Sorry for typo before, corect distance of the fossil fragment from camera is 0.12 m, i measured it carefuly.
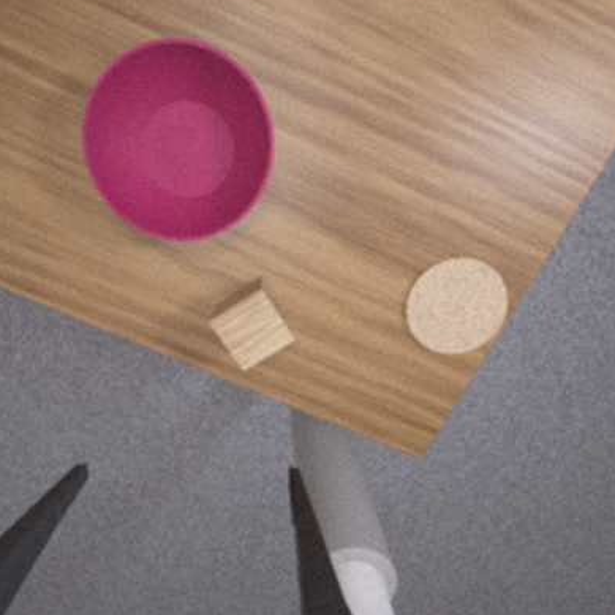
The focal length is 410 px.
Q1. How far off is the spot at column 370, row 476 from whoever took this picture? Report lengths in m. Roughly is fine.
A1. 1.31

